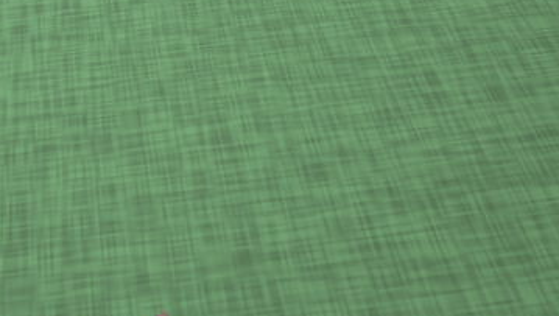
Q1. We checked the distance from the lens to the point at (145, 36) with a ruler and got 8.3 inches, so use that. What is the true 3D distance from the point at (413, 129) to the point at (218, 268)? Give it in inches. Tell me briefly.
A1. I get 3.1 inches.

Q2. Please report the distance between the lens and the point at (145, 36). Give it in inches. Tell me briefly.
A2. The answer is 8.3 inches.

